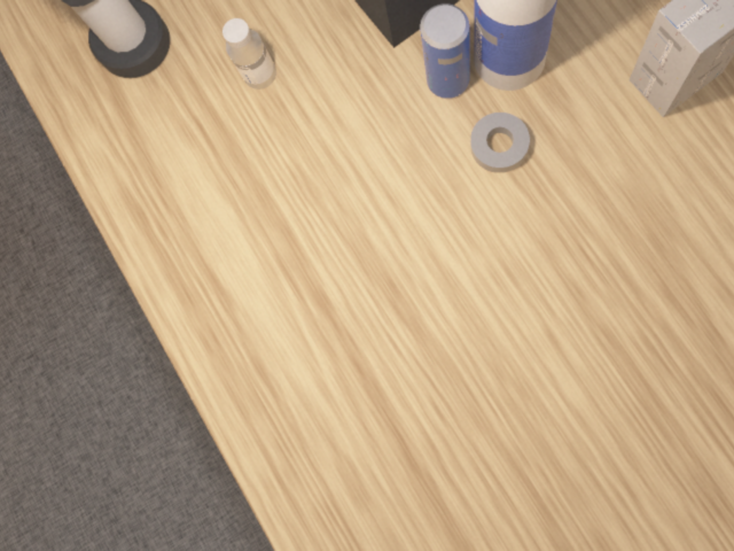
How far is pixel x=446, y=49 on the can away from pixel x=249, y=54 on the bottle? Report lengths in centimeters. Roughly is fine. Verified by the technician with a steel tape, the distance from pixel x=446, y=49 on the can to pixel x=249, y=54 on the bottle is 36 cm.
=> 36
